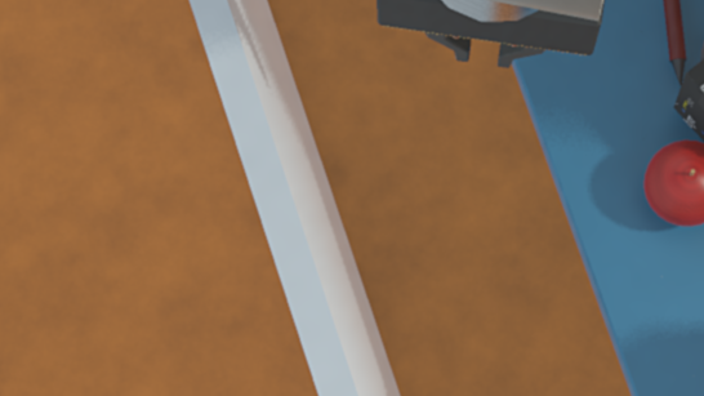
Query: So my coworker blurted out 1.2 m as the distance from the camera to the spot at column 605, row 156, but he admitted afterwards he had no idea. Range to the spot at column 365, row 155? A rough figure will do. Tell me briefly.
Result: 2 m.
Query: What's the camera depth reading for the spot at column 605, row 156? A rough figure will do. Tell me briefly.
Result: It's 1.3 m away.
